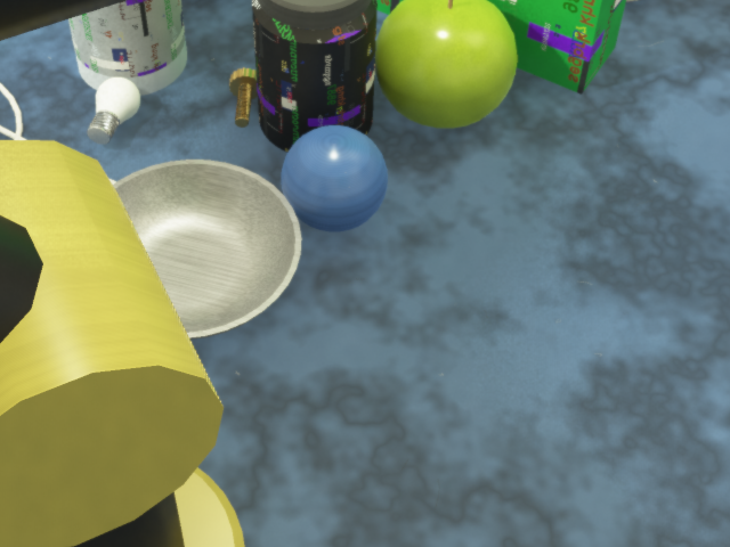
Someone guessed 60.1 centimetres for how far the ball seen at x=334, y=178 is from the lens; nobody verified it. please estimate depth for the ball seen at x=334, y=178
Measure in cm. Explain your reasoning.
Physical size ≈ 5.2 cm
Opposite edges: (282, 178), (387, 178)
Apparent size = 387 - 282 = 105 px
Focal length ≈ 1220 px
Depth = focal length × physical size / apparent size = 1220 × 5.2 / 105 = 60.4 cm
